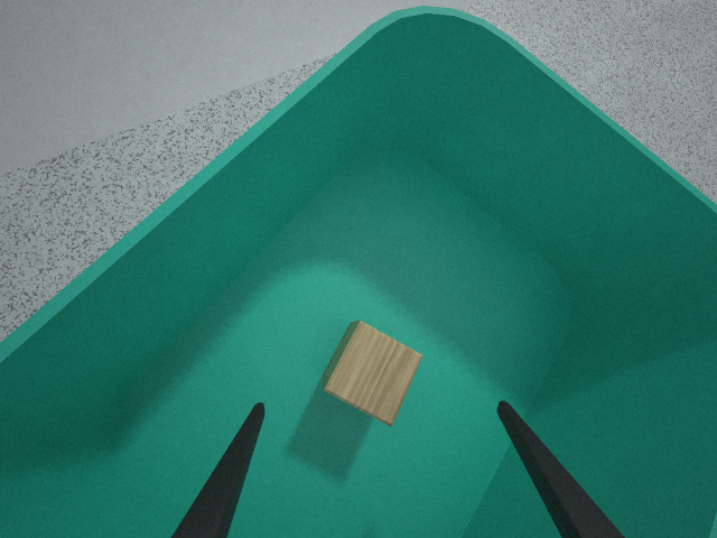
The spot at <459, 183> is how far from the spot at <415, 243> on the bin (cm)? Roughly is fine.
approx 5 cm
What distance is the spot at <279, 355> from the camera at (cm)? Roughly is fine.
14 cm from the camera.
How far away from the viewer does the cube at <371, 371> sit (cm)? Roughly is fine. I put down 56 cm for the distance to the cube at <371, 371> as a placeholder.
The camera is 11 cm from the cube at <371, 371>.
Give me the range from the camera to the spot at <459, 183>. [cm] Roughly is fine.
Around 17 cm.
